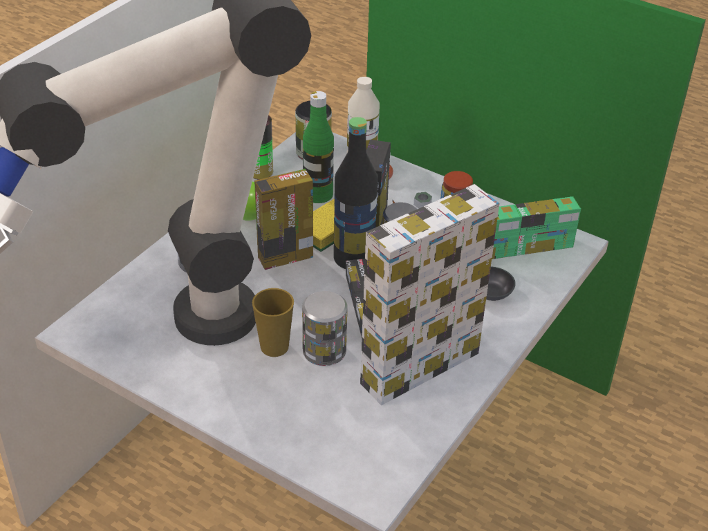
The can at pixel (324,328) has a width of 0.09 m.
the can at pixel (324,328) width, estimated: 0.09 m
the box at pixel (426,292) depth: 2.07 m
